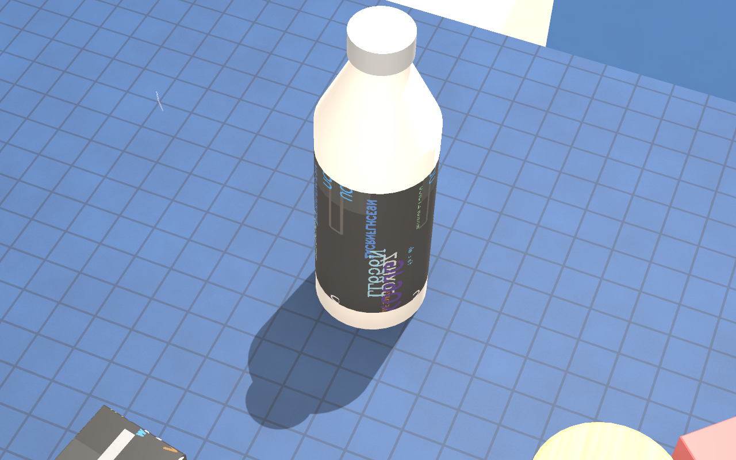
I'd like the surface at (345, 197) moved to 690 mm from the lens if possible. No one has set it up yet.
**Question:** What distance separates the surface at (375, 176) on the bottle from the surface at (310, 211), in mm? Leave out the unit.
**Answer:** 148

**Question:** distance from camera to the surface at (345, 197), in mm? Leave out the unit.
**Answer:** 607

